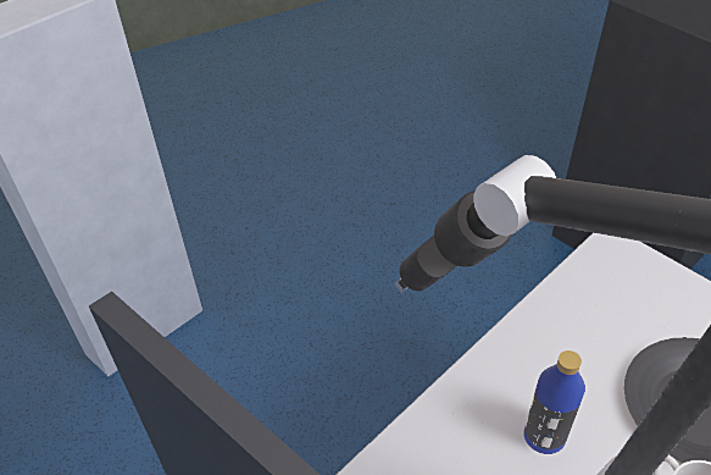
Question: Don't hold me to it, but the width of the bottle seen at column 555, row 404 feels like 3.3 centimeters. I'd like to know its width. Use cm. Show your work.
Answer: Depth ≈ 100.9 cm
Edge pixels: (534, 393), (577, 410)
Apparent span = √((577 - 534)² + (410 - 393)²) = 46 px
Focal length ≈ 750 px
True span = depth × apparent span / focal length = 100.9 × 46 / 750 = 6.2 cm
